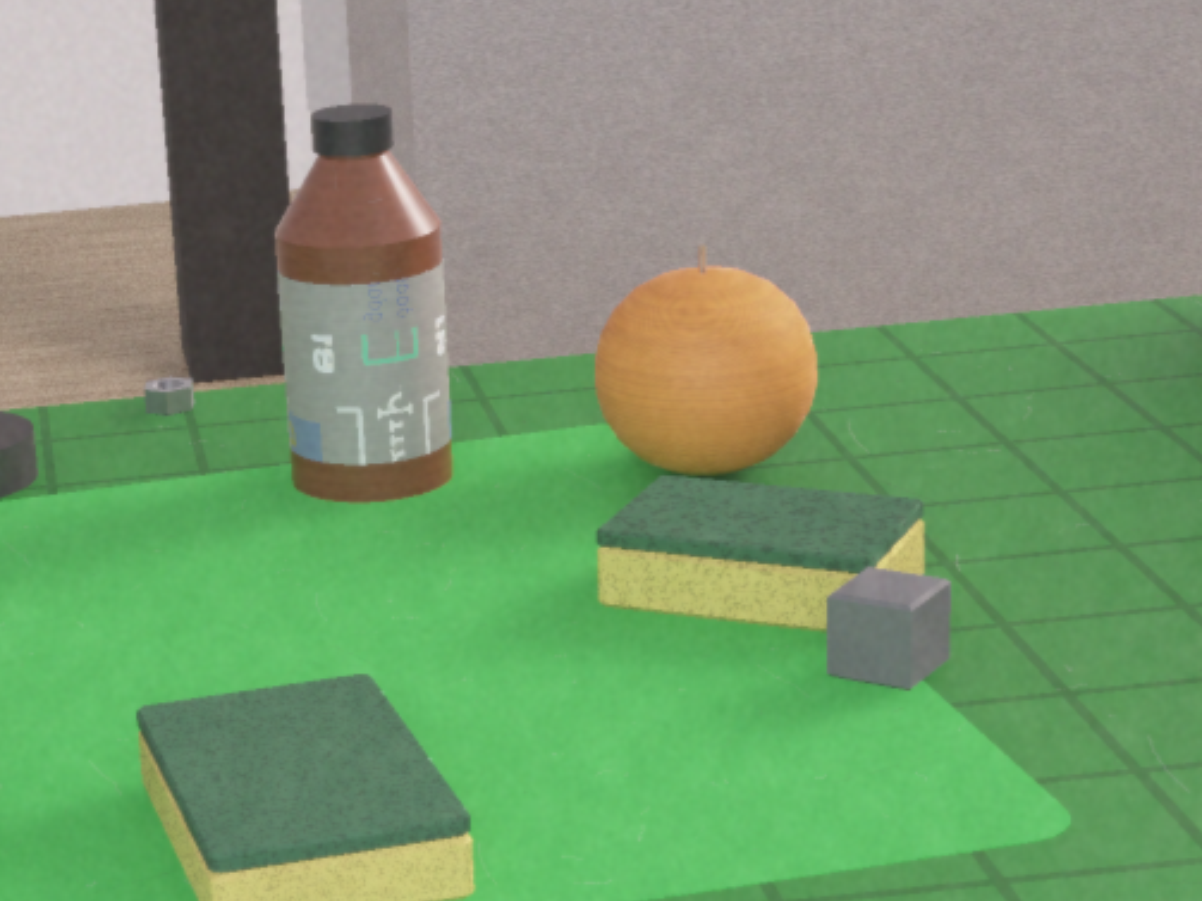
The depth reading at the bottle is 1.135 metres.
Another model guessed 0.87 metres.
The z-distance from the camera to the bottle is 1.135 metres.
